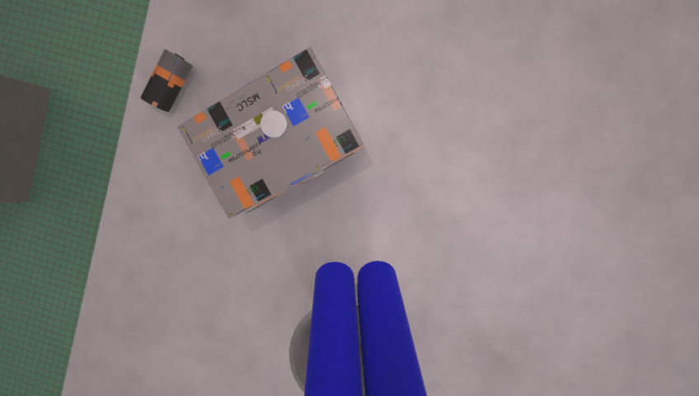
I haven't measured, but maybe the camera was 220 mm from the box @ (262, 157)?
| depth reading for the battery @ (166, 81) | 311 mm |
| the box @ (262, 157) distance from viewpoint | 275 mm |
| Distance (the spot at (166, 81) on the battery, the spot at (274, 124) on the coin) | 123 mm |
